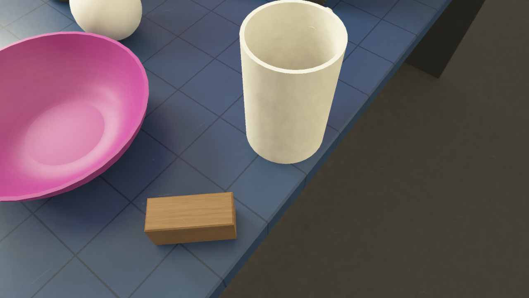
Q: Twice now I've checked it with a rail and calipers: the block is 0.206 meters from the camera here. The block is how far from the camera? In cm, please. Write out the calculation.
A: Distance = 20.6 cm (from the question)
Answer: 20.6 cm
